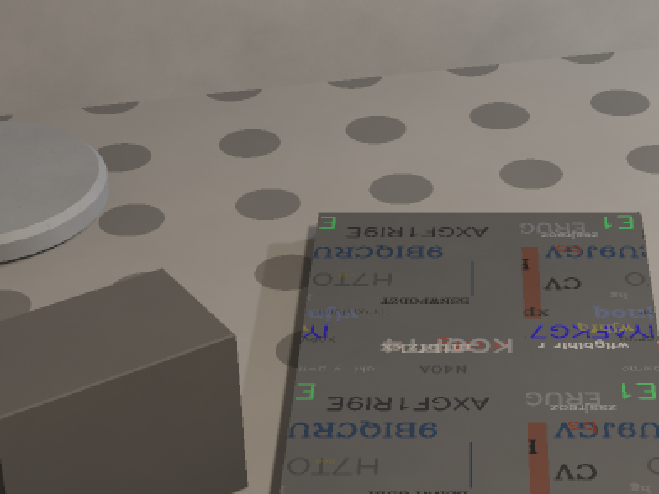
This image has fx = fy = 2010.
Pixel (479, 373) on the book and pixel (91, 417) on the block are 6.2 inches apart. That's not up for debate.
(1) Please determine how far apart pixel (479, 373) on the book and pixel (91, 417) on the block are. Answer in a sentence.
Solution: I get 6.2 inches.
